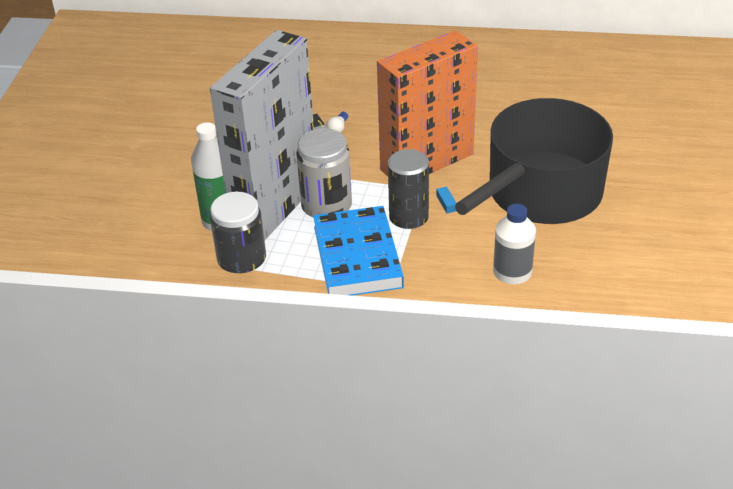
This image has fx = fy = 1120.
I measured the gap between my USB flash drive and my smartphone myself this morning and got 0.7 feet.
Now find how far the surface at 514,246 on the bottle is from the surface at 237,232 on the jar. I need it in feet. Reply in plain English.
Going straight from the surface at 237,232 on the jar to the surface at 514,246 on the bottle covers 1.4 feet.

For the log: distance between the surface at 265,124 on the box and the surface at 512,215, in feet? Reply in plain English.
Measured in 3D, the distance from the surface at 265,124 on the box to the surface at 512,215 is 1.3 feet.

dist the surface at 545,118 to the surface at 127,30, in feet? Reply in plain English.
Between the surface at 545,118 and the surface at 127,30, the distance is 3.1 feet.

